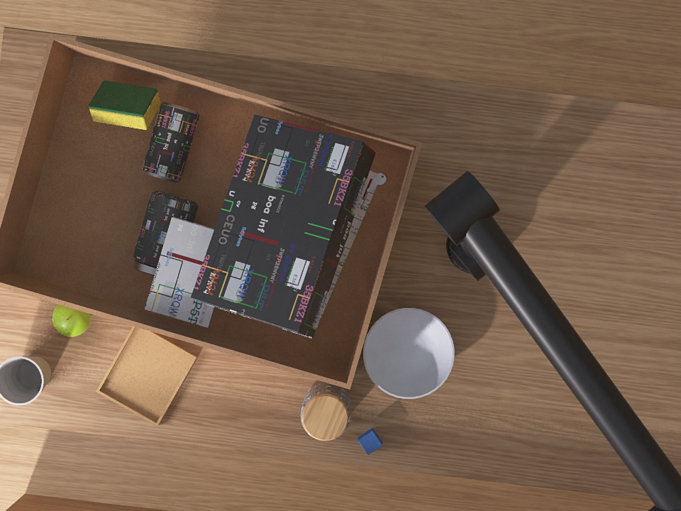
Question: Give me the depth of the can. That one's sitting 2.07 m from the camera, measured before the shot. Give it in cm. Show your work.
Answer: Depth = 207.0 cm (from the question)
Answer: 207.0 cm
